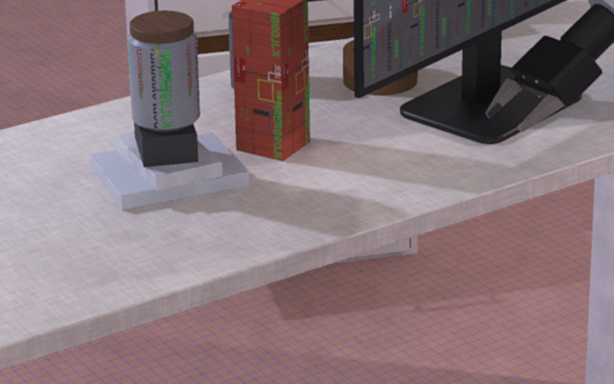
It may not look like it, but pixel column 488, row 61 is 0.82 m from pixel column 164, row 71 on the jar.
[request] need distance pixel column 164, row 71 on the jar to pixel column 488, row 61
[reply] 0.82 m
